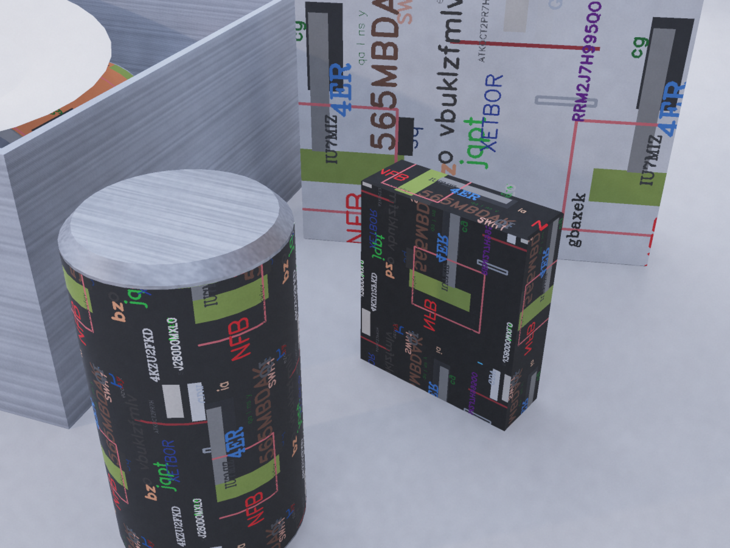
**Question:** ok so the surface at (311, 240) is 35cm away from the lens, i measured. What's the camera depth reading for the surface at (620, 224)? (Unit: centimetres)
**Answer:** 32.5cm

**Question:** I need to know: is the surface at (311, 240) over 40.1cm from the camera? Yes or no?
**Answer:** no

